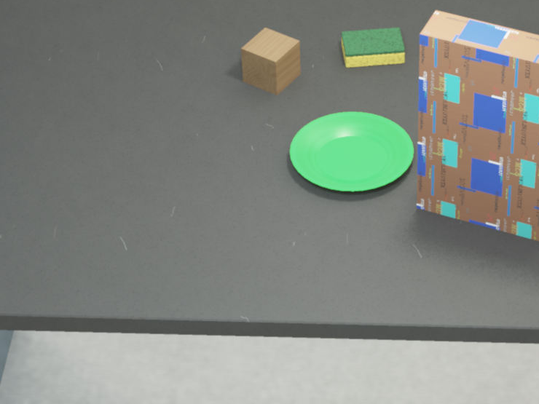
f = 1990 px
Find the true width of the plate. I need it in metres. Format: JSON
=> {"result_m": 0.17}
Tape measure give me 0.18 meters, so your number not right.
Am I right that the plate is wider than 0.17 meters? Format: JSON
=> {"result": true}
